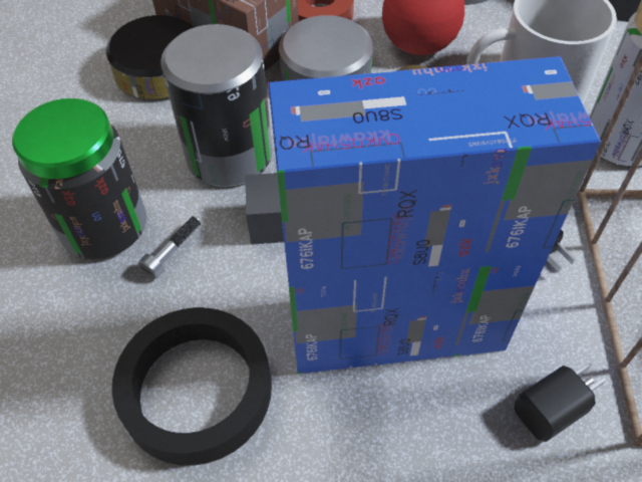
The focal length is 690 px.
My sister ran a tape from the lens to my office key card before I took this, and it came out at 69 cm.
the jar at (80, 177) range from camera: 46 cm.
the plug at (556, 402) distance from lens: 43 cm.
